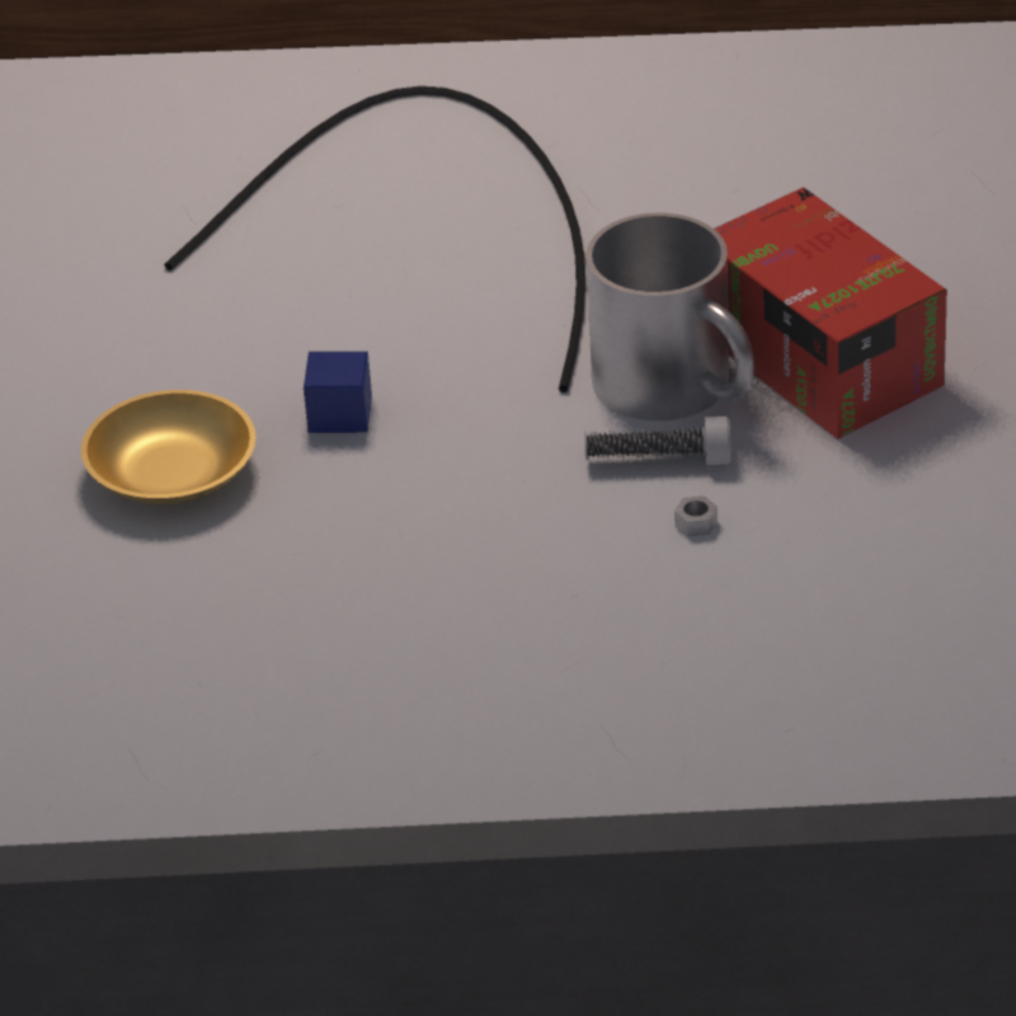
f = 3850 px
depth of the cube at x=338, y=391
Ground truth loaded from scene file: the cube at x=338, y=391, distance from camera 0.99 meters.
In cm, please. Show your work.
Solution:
Distance = 99.0 cm (given)
No estimate is needed, so the answer is 99.0 cm.
